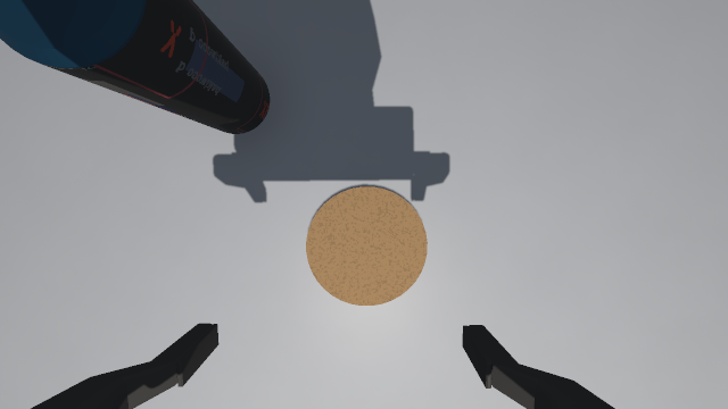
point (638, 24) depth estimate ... 21.9 centimetres
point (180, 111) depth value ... 14.7 centimetres
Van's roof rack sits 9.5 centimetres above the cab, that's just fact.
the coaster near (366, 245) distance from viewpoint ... 22.5 centimetres
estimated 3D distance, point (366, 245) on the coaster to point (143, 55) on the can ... 17.2 centimetres
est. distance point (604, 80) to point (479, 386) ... 27 centimetres
